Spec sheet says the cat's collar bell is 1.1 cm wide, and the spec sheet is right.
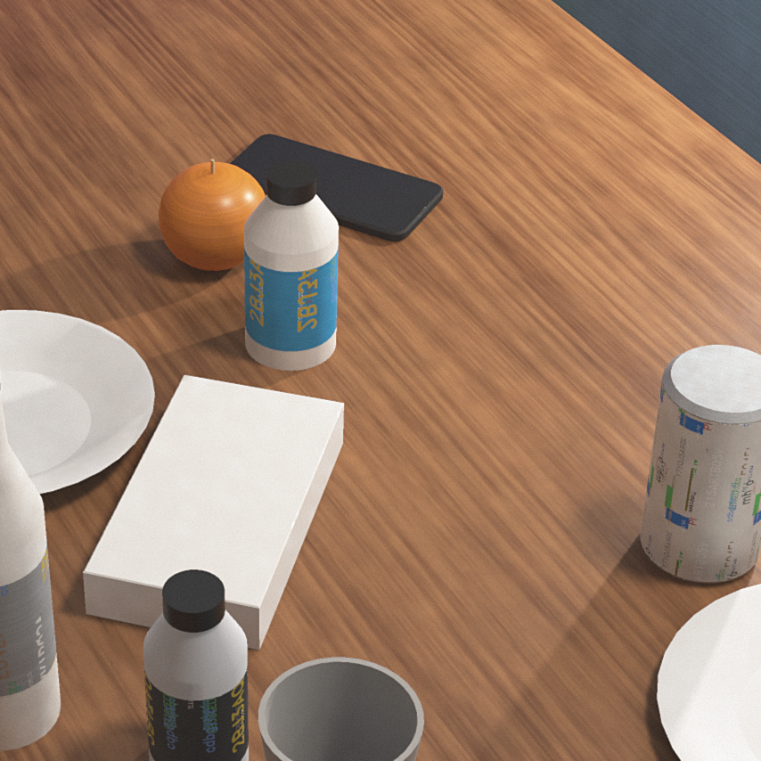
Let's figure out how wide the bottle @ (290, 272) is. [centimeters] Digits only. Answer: 5.7
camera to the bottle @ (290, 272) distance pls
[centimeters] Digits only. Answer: 132
